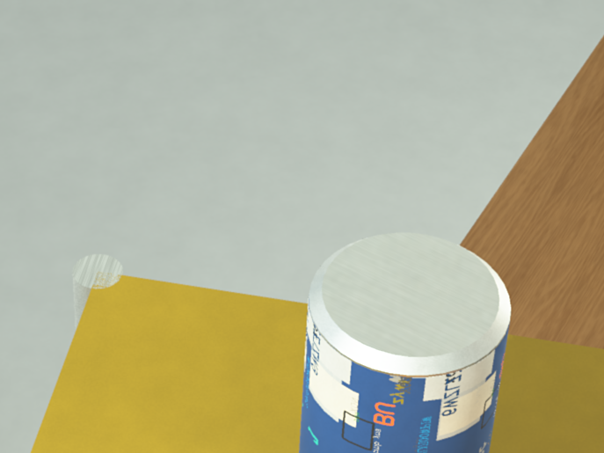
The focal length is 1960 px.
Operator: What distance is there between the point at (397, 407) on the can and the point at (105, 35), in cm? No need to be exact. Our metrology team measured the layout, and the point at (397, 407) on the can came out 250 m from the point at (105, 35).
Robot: It looks closer to 253 centimeters, so I'd double-check that 250 m.
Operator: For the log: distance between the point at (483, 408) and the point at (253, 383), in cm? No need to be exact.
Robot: 15 centimeters
